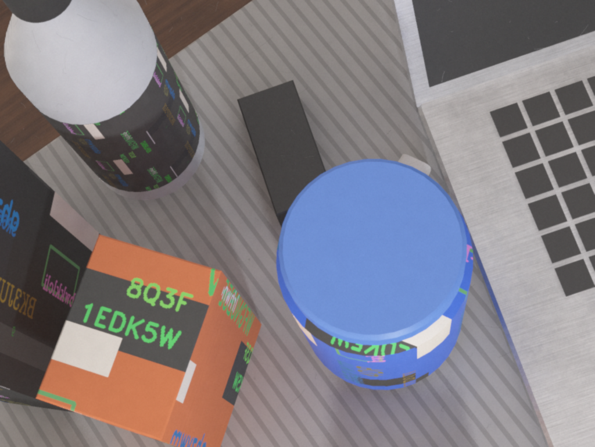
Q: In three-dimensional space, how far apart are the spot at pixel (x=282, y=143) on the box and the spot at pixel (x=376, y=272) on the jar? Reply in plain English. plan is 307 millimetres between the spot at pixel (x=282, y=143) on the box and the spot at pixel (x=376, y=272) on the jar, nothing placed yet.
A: About 160 millimetres apart.
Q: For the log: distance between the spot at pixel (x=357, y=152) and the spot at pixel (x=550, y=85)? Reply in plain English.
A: Close to 114 millimetres.
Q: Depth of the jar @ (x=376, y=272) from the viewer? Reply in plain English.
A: 425 millimetres.
